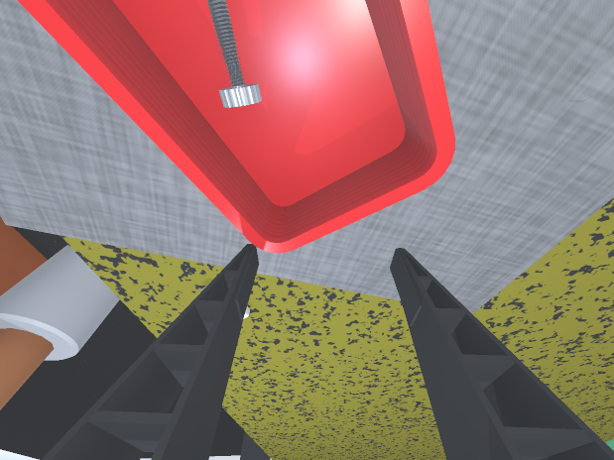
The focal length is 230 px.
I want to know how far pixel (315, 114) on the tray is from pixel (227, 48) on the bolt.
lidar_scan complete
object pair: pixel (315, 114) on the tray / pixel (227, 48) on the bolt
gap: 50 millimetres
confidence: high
50 millimetres

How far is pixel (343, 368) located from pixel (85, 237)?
324 millimetres

